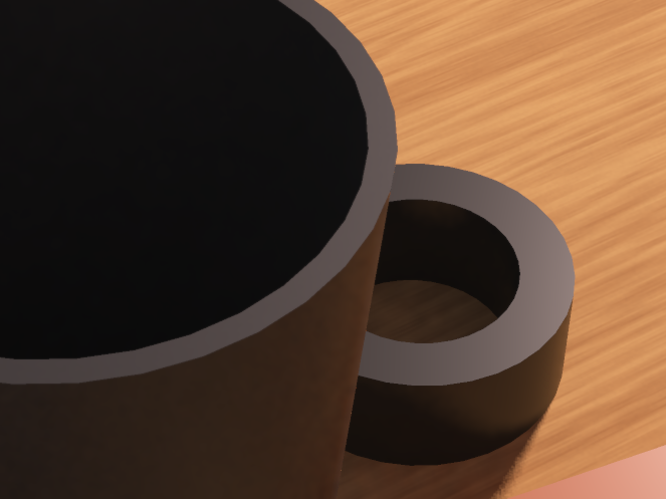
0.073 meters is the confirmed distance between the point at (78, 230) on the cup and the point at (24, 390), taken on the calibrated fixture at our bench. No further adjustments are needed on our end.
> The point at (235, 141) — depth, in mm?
246 millimetres
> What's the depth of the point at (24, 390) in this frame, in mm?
190 millimetres
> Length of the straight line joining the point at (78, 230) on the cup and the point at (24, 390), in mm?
73 millimetres
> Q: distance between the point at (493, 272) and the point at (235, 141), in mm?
105 millimetres
